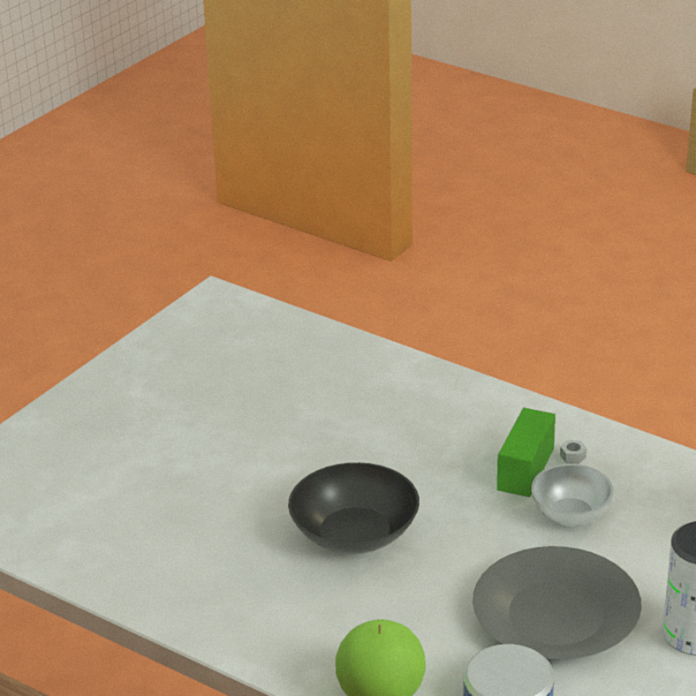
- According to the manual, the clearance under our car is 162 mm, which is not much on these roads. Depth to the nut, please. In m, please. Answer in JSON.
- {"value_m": 2.08}
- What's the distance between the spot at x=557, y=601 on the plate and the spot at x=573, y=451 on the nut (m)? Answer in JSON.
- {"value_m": 0.24}
